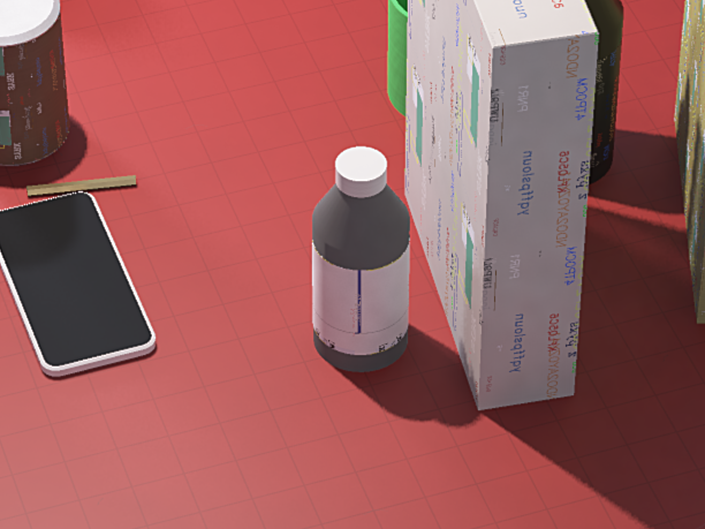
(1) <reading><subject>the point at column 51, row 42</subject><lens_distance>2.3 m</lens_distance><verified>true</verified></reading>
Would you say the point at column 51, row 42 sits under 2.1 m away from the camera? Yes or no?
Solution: No
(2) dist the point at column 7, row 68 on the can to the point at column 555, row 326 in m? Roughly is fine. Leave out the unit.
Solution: 0.5
